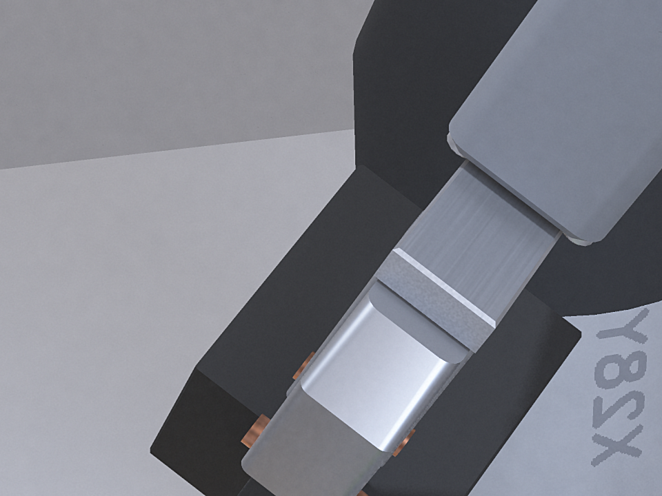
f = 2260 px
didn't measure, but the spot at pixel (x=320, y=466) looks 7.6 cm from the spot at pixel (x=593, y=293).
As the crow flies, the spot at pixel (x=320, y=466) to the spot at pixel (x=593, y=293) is 14.8 cm.
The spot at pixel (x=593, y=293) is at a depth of 41.6 cm.
